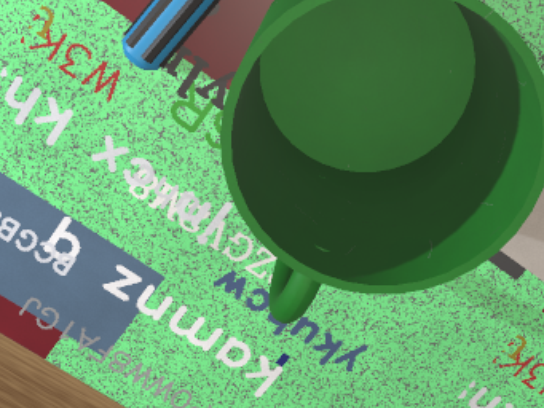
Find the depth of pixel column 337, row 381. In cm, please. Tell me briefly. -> Roughly 35.6 cm.
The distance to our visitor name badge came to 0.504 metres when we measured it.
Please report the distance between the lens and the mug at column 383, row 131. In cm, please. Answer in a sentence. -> It's roughly 30.5 cm from the lens.
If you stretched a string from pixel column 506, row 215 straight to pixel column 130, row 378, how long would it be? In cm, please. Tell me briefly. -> About 21.2 cm apart.
